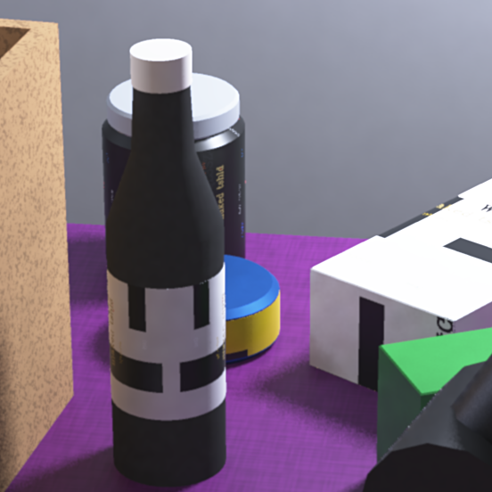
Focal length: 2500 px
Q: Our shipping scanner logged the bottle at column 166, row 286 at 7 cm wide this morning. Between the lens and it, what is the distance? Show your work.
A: True size ~ 7.0 cm, as given
Edge pixels: (107, 265), (224, 261)
Apparent size = sqrt((224 - 107)**2 + (265 - 261)**2) = 117 px
Distance from the camera = focal length * true size / apparent size = 2500 * 7.0 / 117 = 149.6 cm
